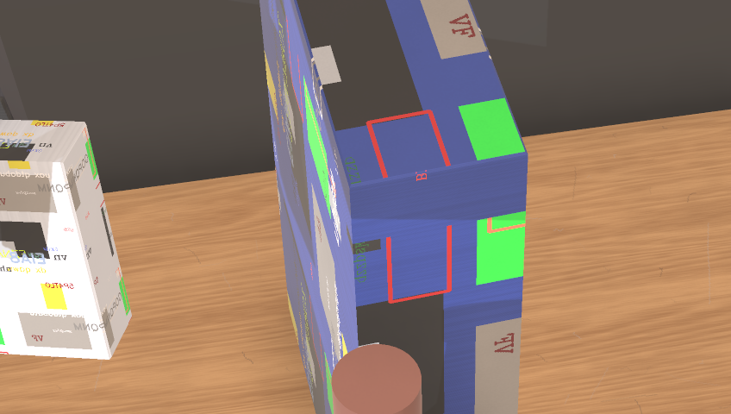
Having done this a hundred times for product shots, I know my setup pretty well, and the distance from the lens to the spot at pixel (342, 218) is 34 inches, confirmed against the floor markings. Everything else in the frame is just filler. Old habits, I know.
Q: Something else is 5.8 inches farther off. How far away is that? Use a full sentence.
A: Going by the figure you gave, it's 39.8 inches.
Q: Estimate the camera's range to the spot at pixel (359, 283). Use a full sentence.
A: The distance between the lens and the spot at pixel (359, 283) is 34 inches.
